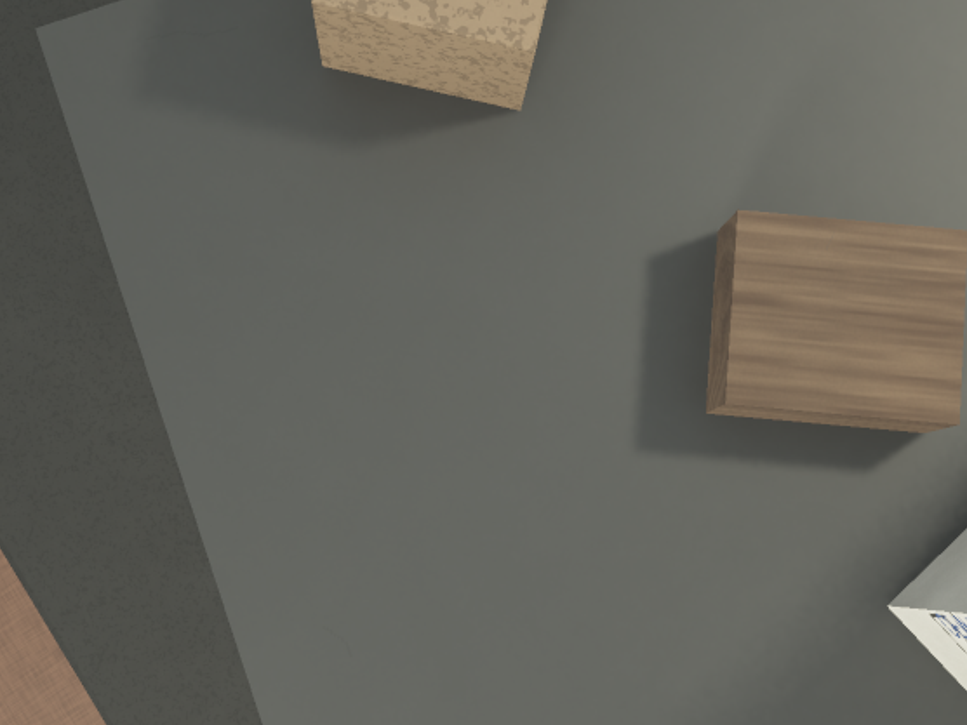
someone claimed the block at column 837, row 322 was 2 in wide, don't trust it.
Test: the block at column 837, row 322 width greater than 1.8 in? Yes.
